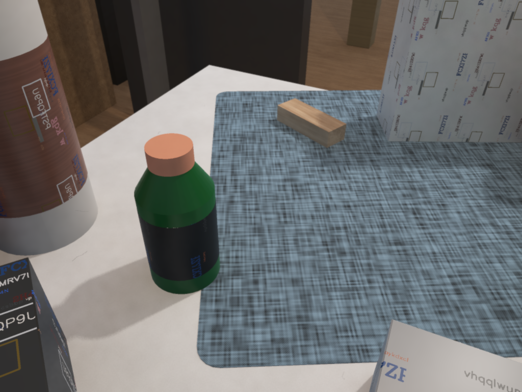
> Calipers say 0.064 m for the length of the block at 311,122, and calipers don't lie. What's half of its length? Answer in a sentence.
Going by the figure you gave, it's 0.032 m.
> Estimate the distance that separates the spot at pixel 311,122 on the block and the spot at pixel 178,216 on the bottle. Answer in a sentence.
From the spot at pixel 311,122 on the block to the spot at pixel 178,216 on the bottle it is 0.183 m.
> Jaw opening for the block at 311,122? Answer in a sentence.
The block at 311,122 measures 0.025 m across.
